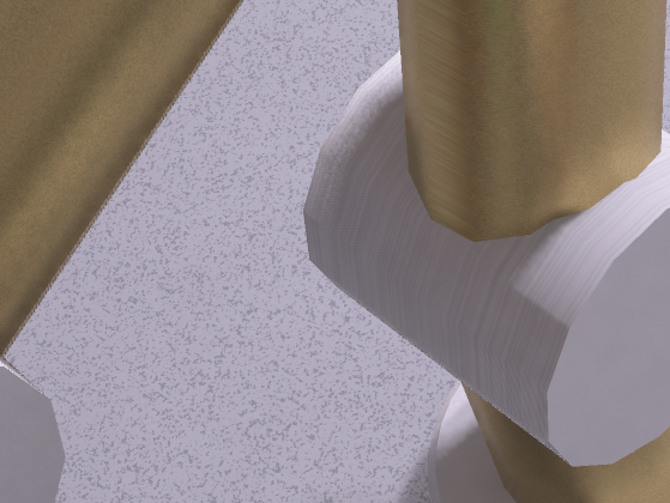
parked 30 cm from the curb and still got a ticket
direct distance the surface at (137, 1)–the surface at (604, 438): 25 cm
